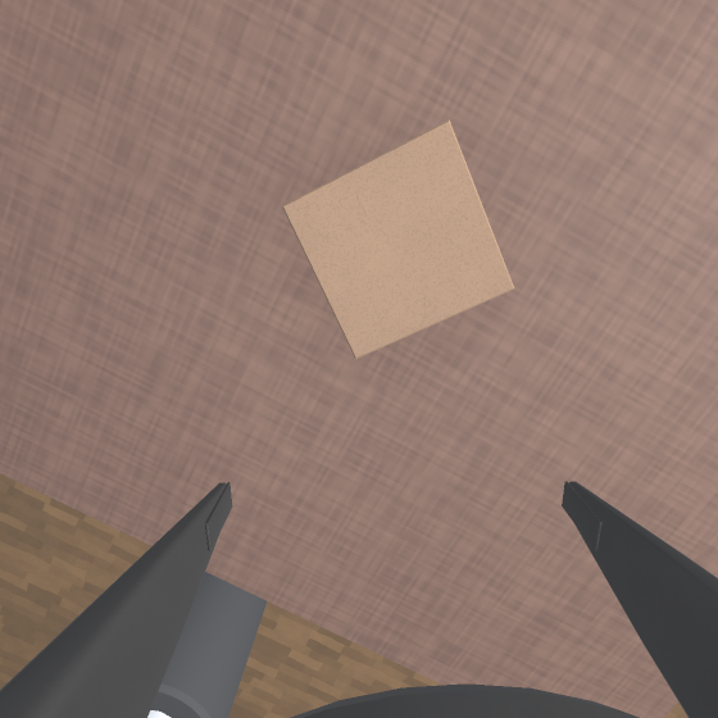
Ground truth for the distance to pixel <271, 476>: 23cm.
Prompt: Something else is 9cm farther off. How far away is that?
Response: 32cm

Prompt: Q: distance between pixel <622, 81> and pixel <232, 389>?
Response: around 21.9cm

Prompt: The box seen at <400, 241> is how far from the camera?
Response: around 17.2cm

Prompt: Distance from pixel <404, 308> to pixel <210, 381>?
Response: around 10.7cm

